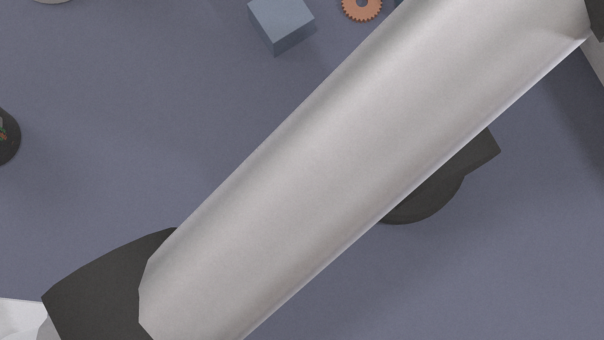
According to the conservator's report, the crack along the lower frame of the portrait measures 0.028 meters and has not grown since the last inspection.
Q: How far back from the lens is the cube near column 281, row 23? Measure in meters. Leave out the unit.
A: 0.802
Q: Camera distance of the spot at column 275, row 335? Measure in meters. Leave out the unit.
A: 0.799
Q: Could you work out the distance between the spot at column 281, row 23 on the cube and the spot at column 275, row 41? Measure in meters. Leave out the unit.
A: 0.017
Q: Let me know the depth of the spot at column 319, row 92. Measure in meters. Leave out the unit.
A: 0.435
